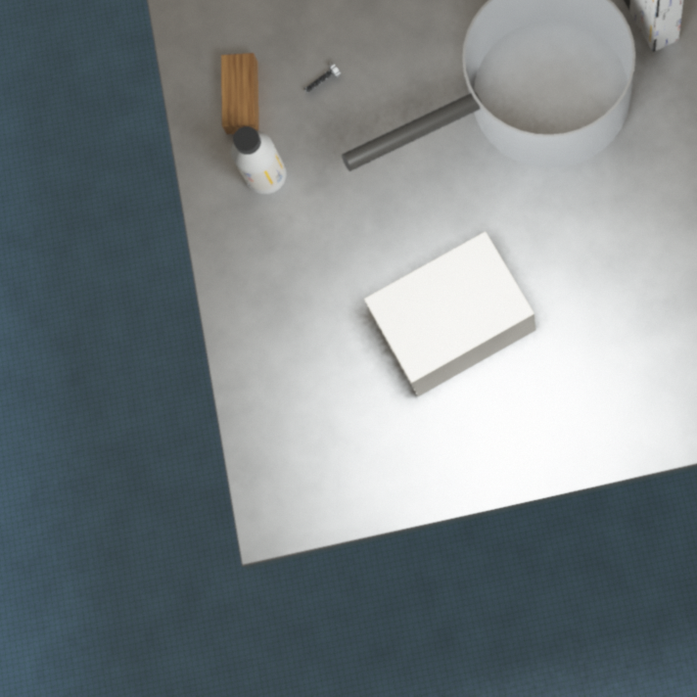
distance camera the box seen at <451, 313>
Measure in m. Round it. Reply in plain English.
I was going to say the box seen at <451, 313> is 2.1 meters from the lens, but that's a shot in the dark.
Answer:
Relative to the camera, the box seen at <451, 313> sits at a depth of 2 meters.
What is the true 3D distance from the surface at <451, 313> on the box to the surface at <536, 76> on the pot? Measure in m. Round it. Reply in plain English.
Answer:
A straight line from the surface at <451, 313> on the box to the surface at <536, 76> on the pot would be 0.3 meters long.
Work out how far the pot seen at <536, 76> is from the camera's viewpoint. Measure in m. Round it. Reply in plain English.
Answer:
Measured from the camera, the pot seen at <536, 76> is 2.1 meters away.
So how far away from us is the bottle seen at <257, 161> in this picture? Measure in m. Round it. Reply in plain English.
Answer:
The distance from the camera to the bottle seen at <257, 161> is 2 meters.
